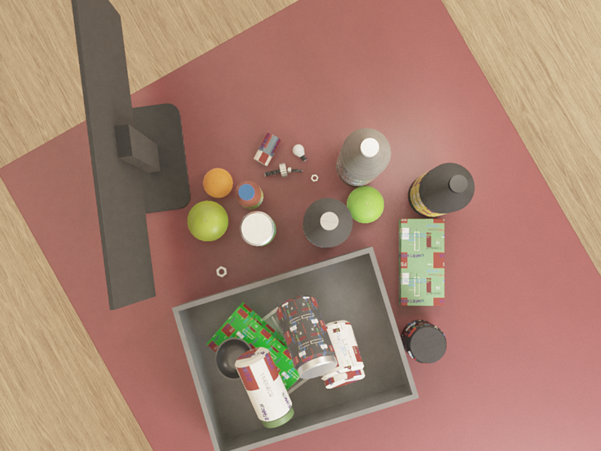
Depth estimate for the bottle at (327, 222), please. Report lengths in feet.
4.4 feet.

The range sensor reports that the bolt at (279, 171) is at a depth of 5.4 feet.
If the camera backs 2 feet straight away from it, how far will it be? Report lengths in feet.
7.4 feet.

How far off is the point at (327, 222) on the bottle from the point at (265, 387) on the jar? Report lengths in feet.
1.2 feet.

